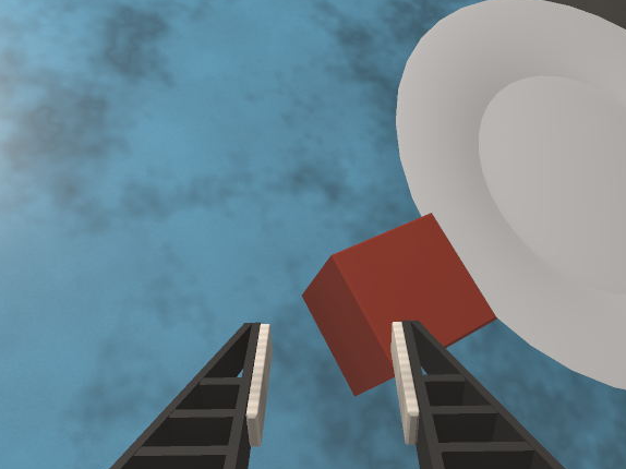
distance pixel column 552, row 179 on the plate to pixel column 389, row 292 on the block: 15.6cm
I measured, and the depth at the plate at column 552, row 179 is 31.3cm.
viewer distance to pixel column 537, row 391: 25.9cm
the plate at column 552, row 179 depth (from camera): 31.3cm
